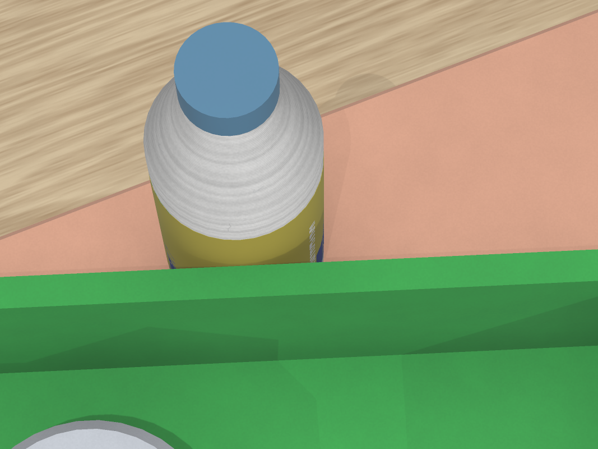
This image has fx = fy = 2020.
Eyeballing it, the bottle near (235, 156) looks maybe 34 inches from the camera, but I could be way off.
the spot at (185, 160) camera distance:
23.7 inches
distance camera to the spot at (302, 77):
61.5 inches
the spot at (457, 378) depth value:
27.9 inches
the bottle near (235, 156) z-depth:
23.4 inches
